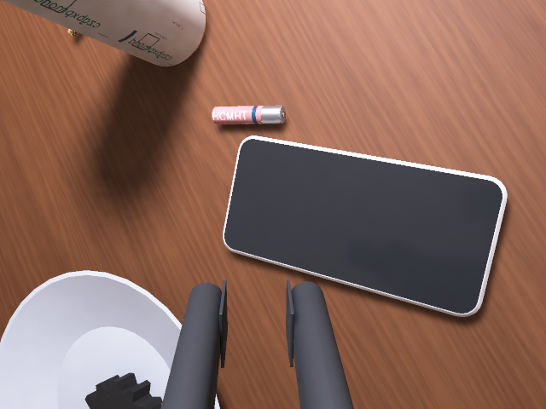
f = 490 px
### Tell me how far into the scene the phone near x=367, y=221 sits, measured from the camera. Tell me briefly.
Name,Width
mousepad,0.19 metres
The depth of the phone near x=367, y=221 is 0.259 metres.

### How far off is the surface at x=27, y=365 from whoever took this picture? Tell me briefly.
The scene depth at the surface at x=27, y=365 is 0.349 metres.

